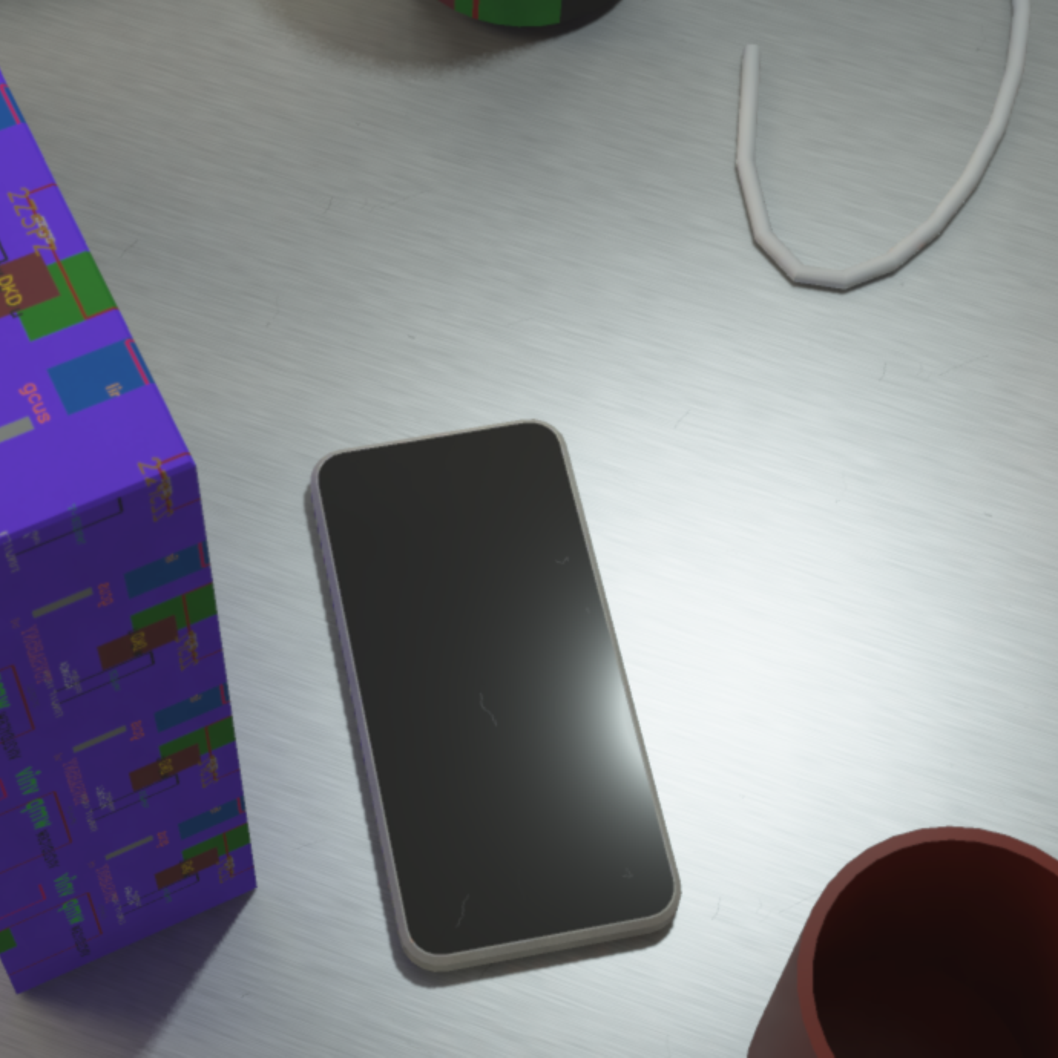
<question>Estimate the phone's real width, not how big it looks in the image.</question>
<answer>6.7 cm wide.</answer>
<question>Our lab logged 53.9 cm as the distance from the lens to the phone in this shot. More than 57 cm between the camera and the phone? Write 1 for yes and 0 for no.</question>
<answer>0</answer>
